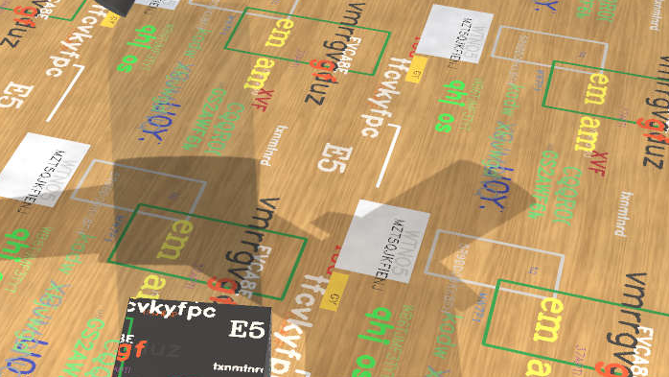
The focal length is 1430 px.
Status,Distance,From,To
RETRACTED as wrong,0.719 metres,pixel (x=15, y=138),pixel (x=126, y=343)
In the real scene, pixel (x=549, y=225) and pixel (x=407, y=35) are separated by 0.296 metres, point to point.
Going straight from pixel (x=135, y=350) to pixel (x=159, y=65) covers 0.551 metres.
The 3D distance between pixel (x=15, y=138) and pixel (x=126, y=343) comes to 0.462 metres.
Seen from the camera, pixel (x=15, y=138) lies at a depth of 1.293 metres.
